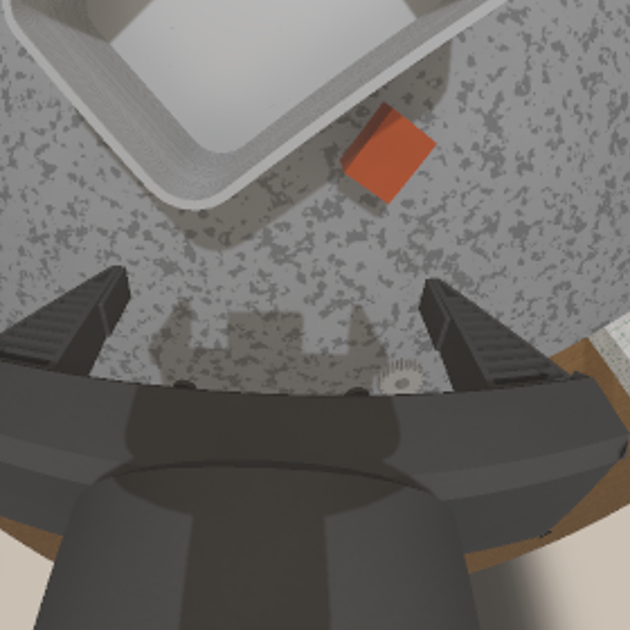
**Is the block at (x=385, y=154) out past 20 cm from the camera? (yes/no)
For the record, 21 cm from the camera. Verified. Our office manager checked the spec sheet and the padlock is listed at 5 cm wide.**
Yes

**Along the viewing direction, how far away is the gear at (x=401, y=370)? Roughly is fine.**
33 cm

